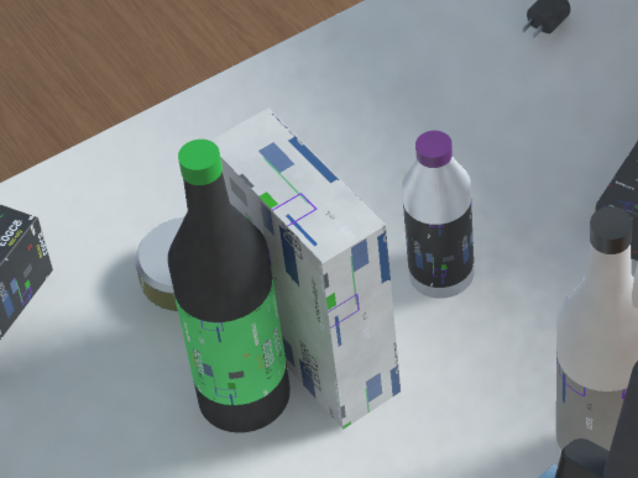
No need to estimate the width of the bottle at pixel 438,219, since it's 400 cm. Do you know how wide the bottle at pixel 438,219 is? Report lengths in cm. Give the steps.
400 cm can't be right, so I'll go by the picture.
Depth ≈ 167.3 cm
Edges: (404, 216), (471, 213)
Size in pixels = √((471 − 404)² + (216 − 213)²) = 67 px
Focal length ≈ 2000 px
Actual size = depth × size in pixels / focal length = 167.3 × 67 / 2000 = 5.6 cm
